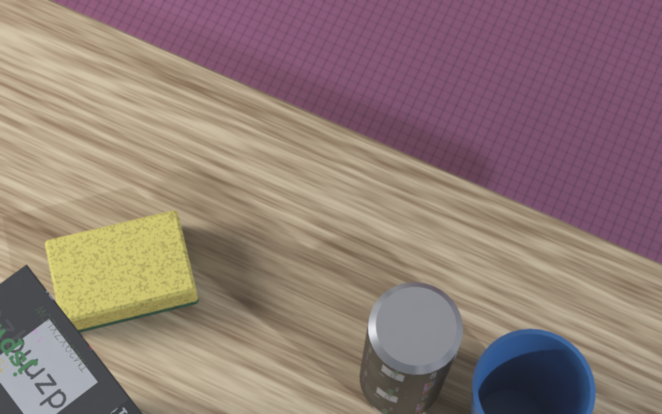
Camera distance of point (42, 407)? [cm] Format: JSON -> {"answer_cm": 61}
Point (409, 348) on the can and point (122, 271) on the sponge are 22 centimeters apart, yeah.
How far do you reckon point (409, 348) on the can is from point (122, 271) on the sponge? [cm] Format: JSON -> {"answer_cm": 22}
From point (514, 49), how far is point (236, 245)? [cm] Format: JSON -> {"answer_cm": 103.5}
